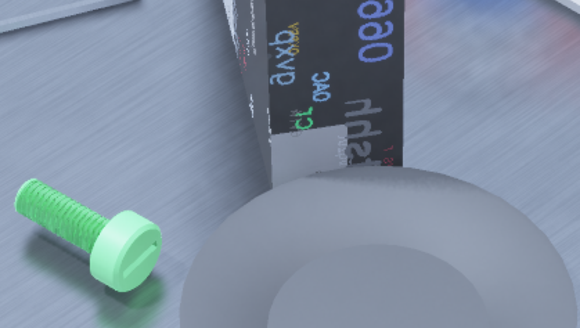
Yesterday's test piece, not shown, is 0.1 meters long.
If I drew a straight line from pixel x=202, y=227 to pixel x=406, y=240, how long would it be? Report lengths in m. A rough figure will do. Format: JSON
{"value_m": 0.08}

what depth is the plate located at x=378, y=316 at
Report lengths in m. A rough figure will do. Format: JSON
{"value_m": 1.09}

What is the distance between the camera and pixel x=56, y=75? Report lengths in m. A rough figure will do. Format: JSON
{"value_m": 1.19}

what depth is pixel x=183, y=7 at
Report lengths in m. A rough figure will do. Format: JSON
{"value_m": 1.22}

